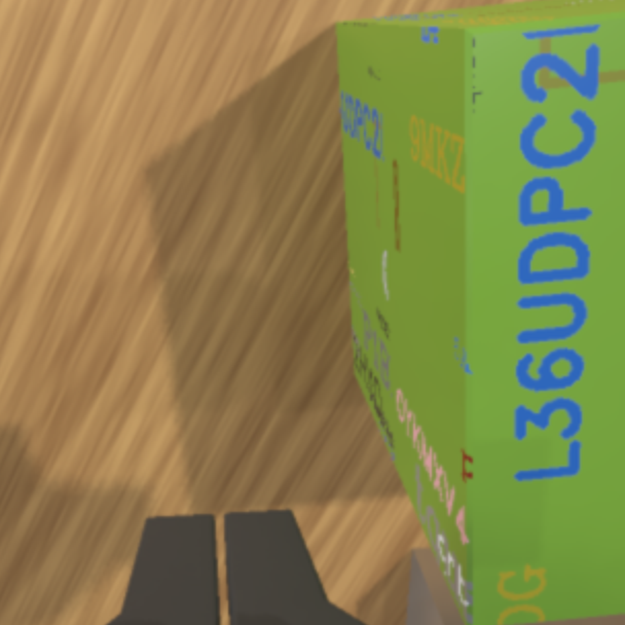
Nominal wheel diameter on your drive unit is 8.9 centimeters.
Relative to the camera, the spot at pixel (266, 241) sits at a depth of 20.9 centimeters.
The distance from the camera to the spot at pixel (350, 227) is 20.4 centimeters.
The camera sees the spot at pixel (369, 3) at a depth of 18.9 centimeters.
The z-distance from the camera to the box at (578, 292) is 11.6 centimeters.
